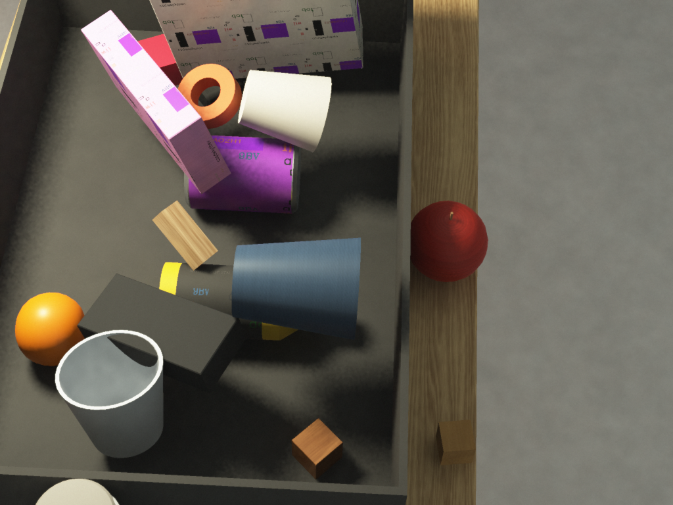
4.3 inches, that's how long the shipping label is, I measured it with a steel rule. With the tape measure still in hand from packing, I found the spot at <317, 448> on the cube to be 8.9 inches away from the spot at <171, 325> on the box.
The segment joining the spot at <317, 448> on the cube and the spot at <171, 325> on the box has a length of 8.9 inches.
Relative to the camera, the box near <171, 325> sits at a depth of 52.5 inches.
